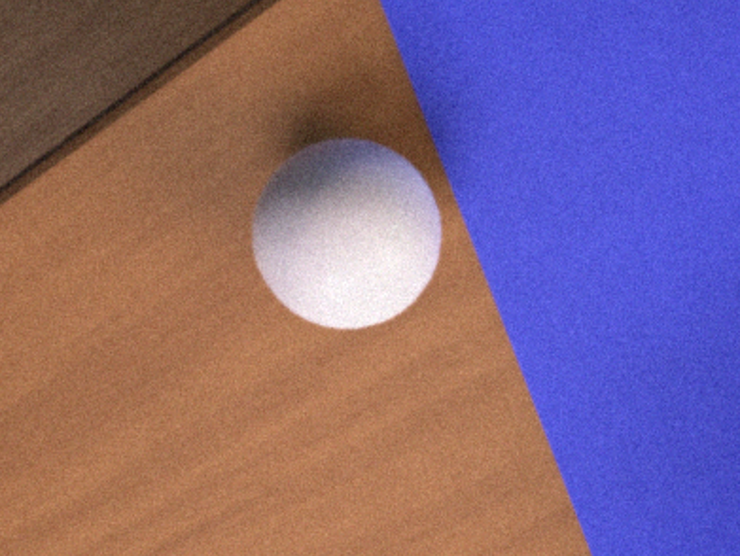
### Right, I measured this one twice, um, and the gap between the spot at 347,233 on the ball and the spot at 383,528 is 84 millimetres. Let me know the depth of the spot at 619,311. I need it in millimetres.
175 millimetres.

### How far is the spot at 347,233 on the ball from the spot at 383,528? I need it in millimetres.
84 millimetres.

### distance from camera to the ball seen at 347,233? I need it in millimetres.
145 millimetres.

